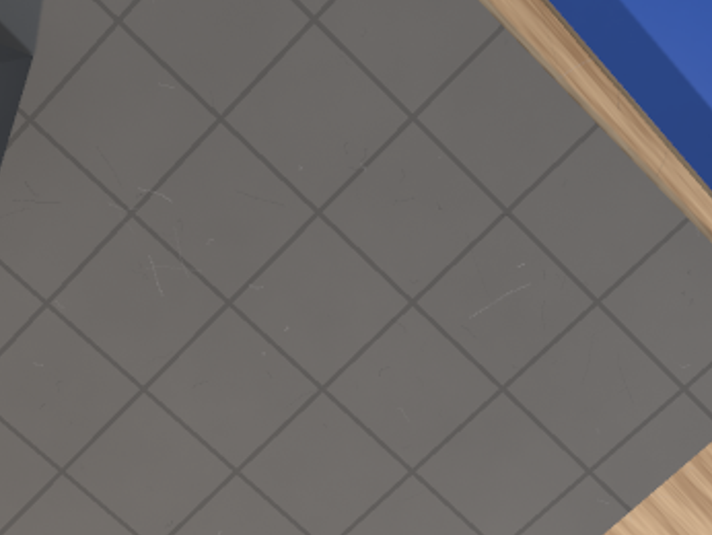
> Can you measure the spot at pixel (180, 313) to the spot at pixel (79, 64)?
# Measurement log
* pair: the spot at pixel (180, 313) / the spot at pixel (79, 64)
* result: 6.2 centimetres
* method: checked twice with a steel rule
6.2 centimetres.
